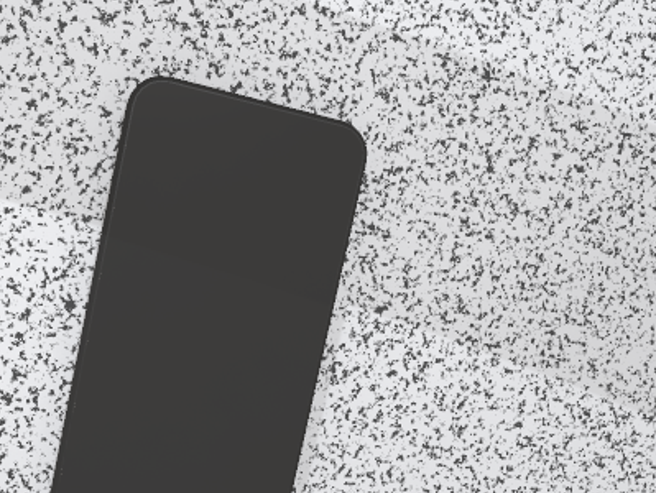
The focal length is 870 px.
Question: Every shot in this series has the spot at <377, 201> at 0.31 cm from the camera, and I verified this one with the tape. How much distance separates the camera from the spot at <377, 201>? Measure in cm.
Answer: Roughly 29.5 cm. The 0.31 cm figure must have the wrong number or unit.

